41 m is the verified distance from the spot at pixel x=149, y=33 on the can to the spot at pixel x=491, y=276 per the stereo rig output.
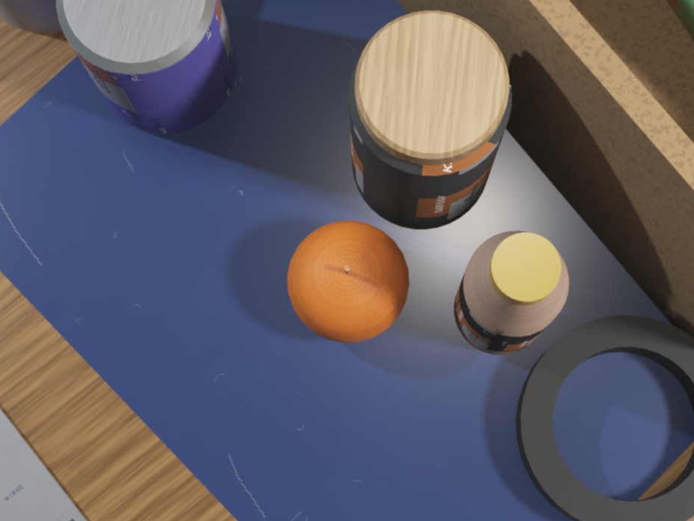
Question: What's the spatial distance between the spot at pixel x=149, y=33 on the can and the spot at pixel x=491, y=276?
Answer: 41 m can't be right. It looks like about 0.191 m.

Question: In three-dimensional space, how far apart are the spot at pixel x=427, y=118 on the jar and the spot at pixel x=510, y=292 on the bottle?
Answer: 0.082 m

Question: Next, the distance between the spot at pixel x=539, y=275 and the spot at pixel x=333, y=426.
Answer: 0.167 m

